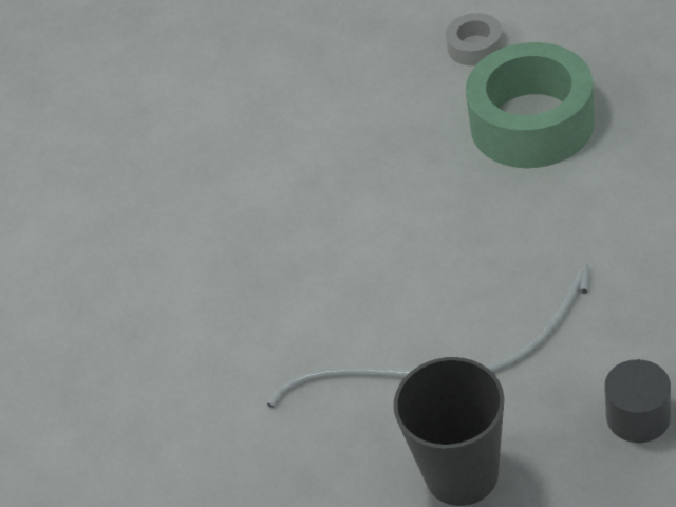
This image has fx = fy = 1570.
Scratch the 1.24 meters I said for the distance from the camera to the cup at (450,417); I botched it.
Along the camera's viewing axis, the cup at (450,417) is 1.19 meters out.
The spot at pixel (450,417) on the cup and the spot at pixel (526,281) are 0.17 meters apart.
